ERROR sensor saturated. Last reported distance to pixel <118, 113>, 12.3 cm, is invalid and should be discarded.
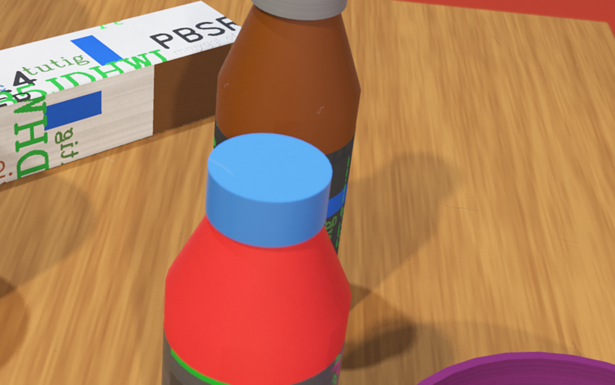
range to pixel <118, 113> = 47.6 cm
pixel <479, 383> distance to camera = 33.2 cm
